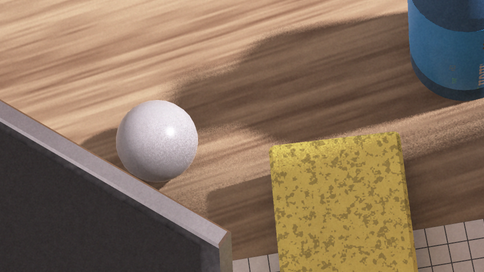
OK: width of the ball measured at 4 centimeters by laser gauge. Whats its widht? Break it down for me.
Physical size = 4.0 cm (given)
Answer: 4.0 cm
